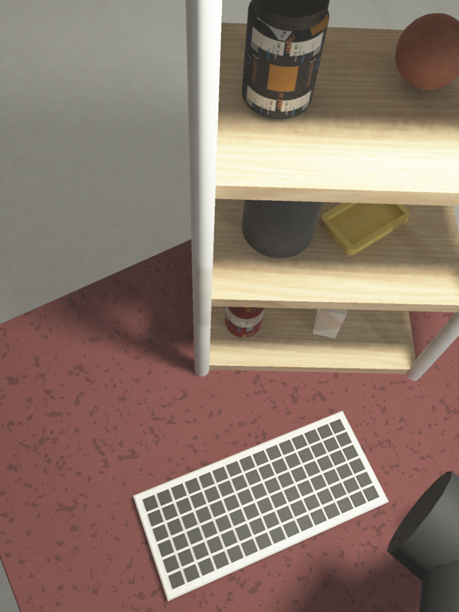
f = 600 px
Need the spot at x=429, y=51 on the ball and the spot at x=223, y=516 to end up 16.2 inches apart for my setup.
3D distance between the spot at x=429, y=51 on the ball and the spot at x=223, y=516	22.2 inches
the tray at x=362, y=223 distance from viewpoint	28.3 inches
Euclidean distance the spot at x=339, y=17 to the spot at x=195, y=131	86.4 inches
